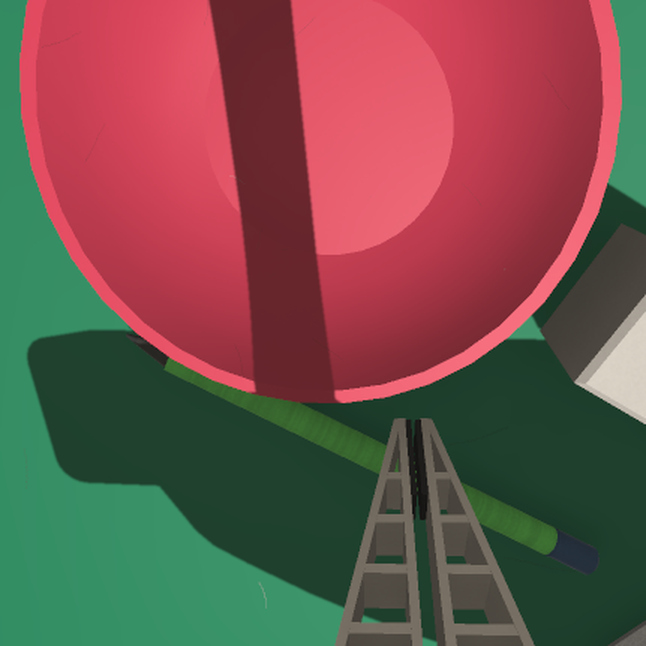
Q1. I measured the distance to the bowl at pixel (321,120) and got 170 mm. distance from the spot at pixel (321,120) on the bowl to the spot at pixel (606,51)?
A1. It comes to 80 mm.

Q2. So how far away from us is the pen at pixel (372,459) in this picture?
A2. The depth is 204 mm.

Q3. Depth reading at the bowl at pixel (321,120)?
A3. Using the given value, 170 mm.

